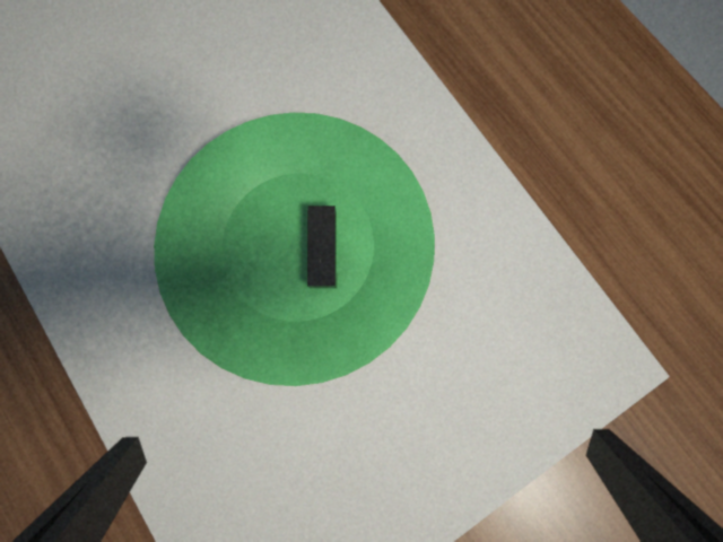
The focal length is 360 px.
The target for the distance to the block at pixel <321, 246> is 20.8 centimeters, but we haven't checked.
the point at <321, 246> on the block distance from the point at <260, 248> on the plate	4.7 centimeters
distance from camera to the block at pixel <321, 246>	23.3 centimeters
